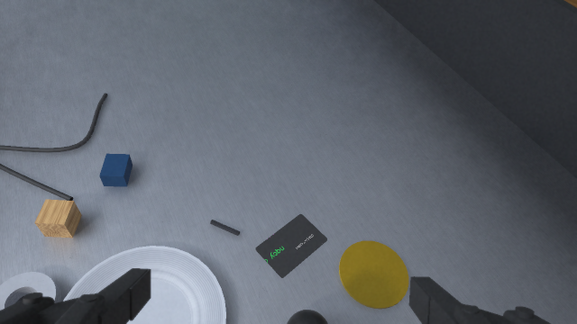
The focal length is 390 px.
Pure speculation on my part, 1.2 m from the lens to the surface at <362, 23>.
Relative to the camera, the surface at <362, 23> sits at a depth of 0.9 m.
